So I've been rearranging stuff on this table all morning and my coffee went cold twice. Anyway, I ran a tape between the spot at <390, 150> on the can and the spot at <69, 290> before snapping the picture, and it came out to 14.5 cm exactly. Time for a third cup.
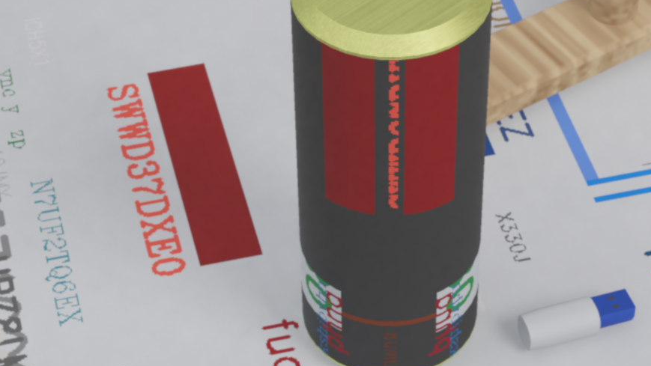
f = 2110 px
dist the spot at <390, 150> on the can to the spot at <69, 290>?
14.5 cm.
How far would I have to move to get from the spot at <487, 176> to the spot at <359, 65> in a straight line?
15.9 cm.
